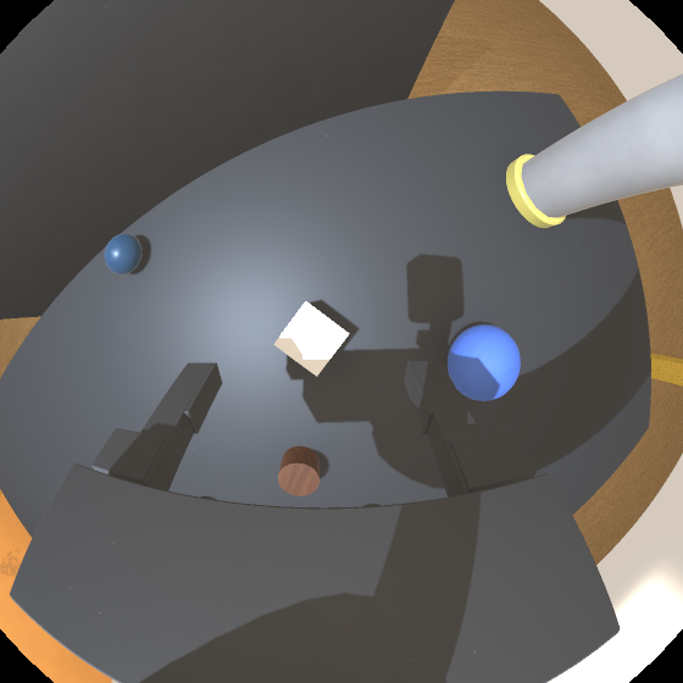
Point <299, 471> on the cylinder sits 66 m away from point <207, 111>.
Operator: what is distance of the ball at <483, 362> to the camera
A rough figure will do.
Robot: 19 cm
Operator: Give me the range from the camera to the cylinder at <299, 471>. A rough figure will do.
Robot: 22 cm
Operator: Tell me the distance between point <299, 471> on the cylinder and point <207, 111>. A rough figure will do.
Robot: About 66 cm, going by the photo. Is 66 m a typo?
